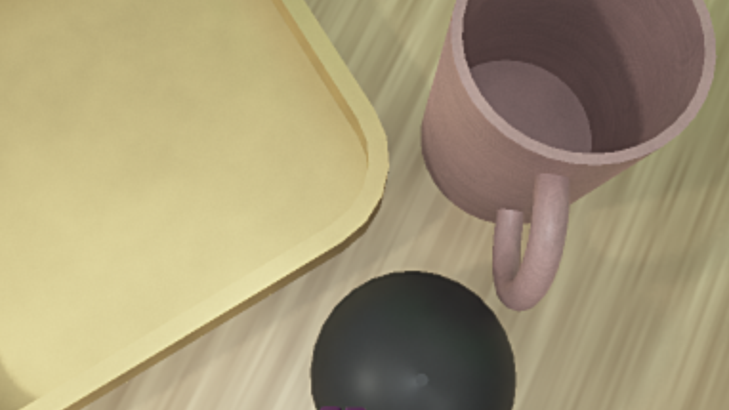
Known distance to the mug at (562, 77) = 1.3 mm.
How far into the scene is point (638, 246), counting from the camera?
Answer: 252 mm
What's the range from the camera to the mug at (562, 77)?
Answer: I think there's been a mix-up: it looks like 259 mm, not 1.3 mm.
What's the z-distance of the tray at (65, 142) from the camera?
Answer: 256 mm
